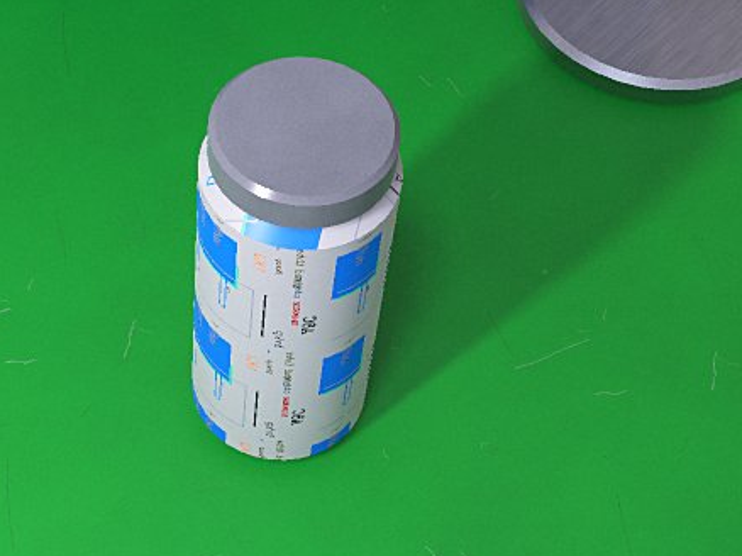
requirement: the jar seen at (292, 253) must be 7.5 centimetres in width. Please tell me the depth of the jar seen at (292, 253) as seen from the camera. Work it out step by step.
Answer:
Physical span: about 5.9 cm
Edge pixels: (196, 253), (386, 261)
Span in pixels = sqrt((386 - 196)^2 + (261 - 253)^2) = 190 px
Focal length: about 1890 px
Distance from the camera = focal length * physical span / span in pixels = 1890 * 5.9 / 190 = 58.7 cm
